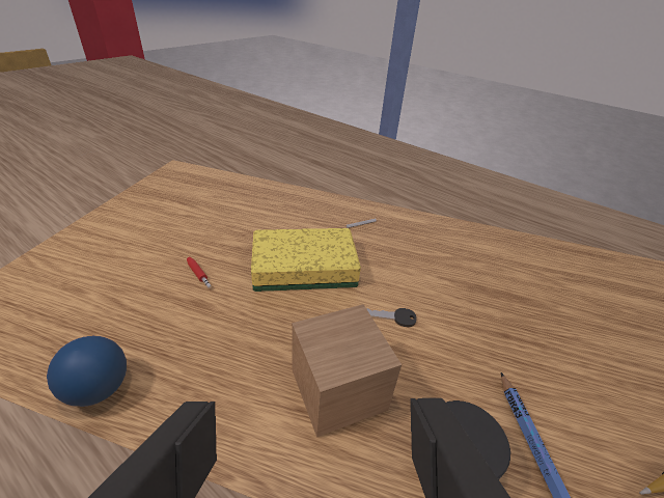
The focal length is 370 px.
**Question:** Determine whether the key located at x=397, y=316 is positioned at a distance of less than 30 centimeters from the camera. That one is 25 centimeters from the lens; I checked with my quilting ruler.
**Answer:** Yep.

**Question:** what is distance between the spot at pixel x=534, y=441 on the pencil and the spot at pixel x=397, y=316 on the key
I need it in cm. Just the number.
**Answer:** 10

